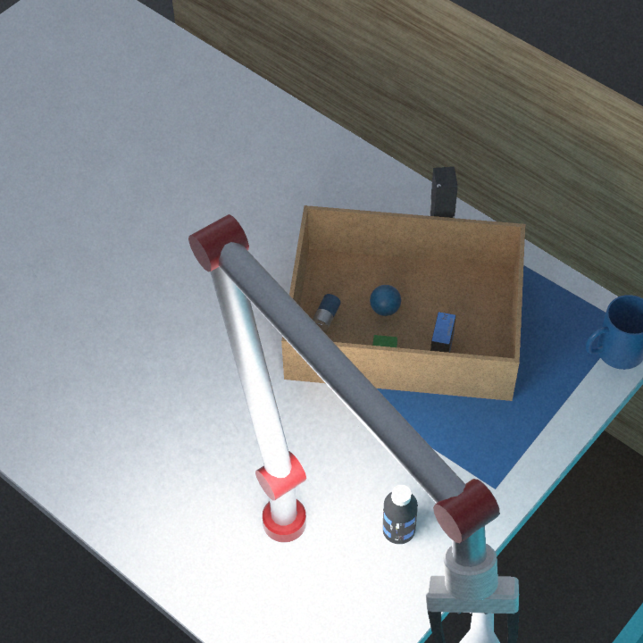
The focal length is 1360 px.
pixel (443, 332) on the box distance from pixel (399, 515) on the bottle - 0.4 m
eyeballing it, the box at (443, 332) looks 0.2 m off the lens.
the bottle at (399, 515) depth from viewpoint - 2.1 m
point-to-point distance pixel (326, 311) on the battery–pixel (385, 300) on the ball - 0.1 m
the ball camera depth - 2.4 m
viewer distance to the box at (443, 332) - 2.4 m
